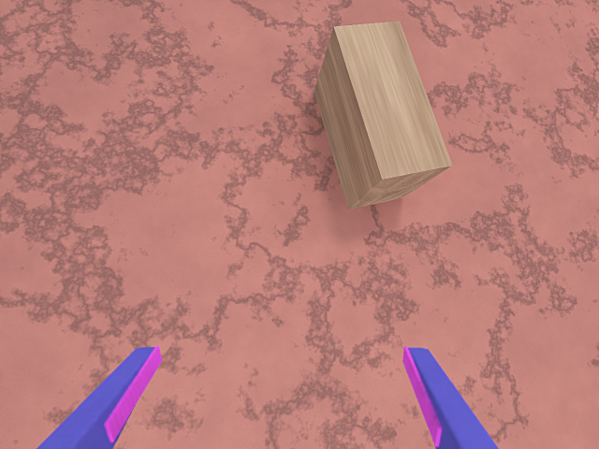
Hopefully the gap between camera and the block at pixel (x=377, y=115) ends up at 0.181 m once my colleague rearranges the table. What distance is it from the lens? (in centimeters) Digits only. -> 22.4
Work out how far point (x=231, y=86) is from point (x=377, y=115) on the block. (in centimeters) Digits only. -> 15.5
